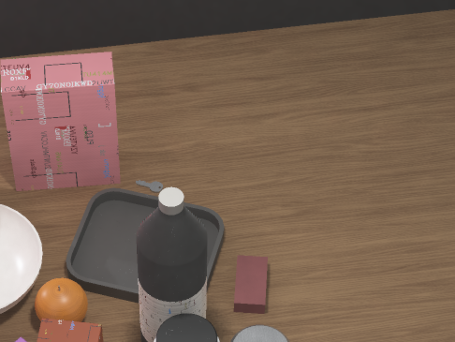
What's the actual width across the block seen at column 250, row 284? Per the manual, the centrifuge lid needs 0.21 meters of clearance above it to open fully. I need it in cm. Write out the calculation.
Depth ≈ 195.4 cm
Edges: (235, 283), (265, 285)
Size in pixels = √((265 − 235)² + (285 − 283)²) = 30 px
Focal length ≈ 1410 px
True size = depth × size in pixels ÷ focal length = 195.4 × 30 ÷ 1410 = 4.2 cm
